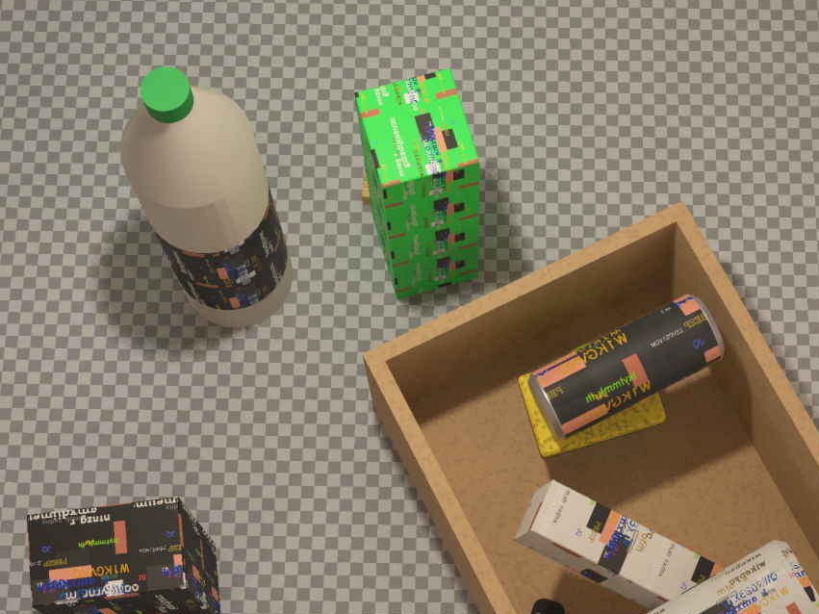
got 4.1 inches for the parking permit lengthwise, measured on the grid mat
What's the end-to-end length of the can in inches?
5.4 inches
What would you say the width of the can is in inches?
2.1 inches
